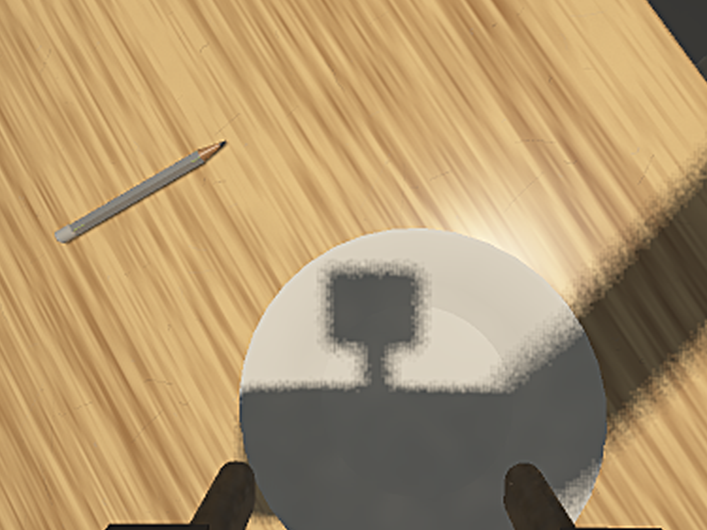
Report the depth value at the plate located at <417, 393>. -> 25.2 cm.
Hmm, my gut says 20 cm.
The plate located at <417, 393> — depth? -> 25.2 cm.
